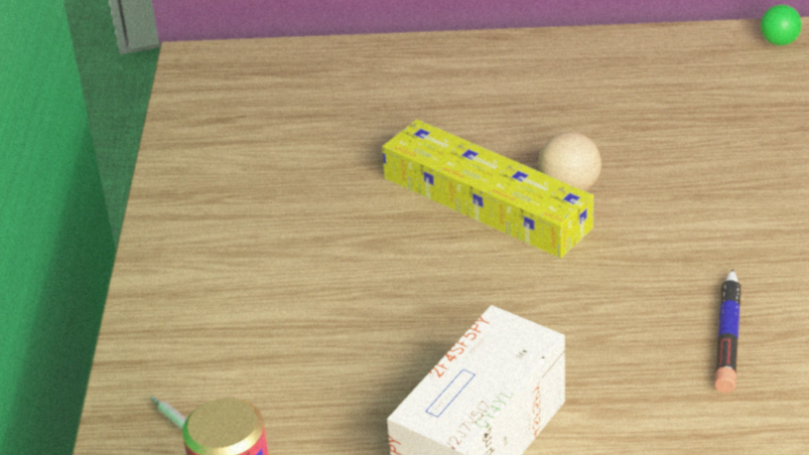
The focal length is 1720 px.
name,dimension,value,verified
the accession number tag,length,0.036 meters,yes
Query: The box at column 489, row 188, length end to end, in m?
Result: Approx. 0.2 meters.
